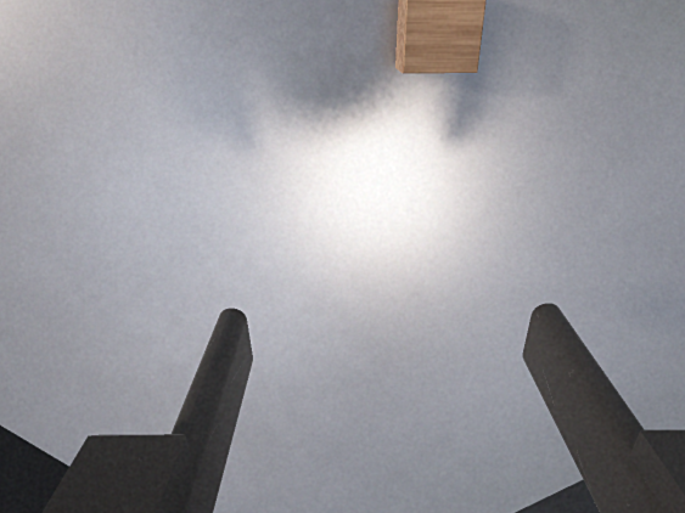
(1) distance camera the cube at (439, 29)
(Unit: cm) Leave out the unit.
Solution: 17.3
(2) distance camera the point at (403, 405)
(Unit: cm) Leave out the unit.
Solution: 30
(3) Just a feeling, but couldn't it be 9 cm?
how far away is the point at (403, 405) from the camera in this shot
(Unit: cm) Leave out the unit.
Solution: 30
